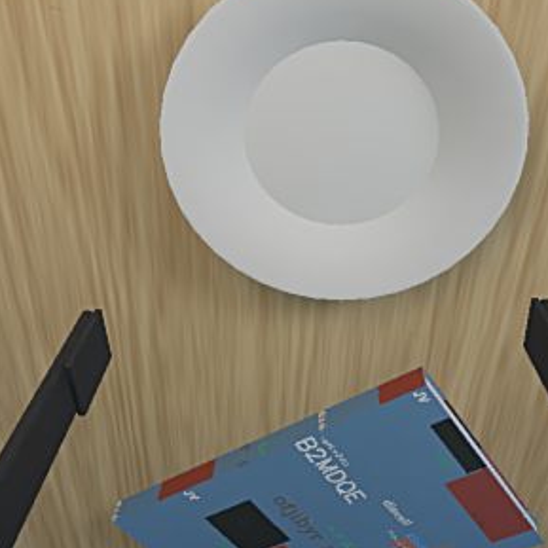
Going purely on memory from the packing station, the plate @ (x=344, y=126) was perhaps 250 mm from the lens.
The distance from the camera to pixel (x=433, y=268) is 271 mm.
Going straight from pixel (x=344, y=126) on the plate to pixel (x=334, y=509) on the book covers 251 mm.
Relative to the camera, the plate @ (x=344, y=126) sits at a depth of 249 mm.
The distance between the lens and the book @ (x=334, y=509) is 382 mm.
